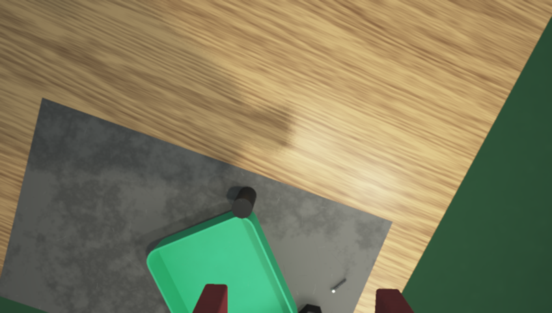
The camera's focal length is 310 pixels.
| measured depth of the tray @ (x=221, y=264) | 20.1 inches |
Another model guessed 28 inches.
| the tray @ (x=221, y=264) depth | 20.1 inches |
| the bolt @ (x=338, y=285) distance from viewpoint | 20 inches |
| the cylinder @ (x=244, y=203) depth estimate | 16.8 inches |
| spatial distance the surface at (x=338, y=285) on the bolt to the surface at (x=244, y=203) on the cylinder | 8.8 inches |
